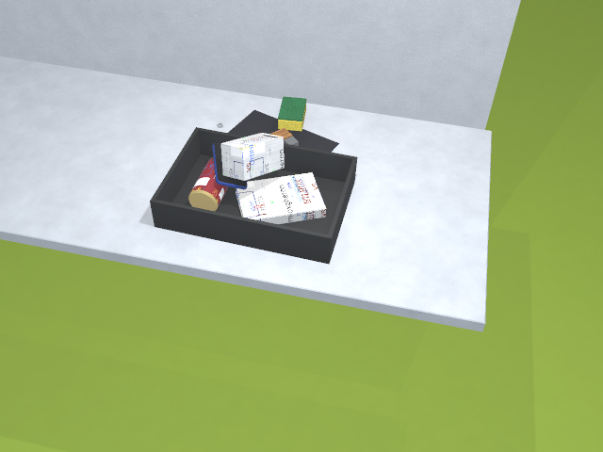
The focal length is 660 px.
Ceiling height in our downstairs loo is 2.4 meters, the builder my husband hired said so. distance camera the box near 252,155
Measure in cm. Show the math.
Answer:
True span ≈ 8.4 cm
Endpoints: (248, 137), (258, 175)
Span in the image = √((258 − 248)² + (175 − 137)²) = 39 px
Distance from the camera = focal length × true span / span in the image = 660 × 8.4 / 39 = 142.2 cm
